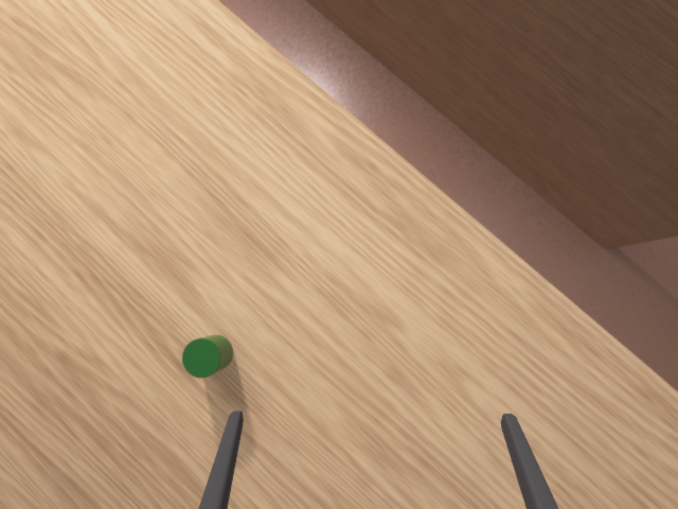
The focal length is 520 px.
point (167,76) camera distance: 41.7 cm
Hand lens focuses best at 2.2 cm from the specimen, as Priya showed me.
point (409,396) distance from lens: 38.3 cm
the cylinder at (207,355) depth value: 36.4 cm
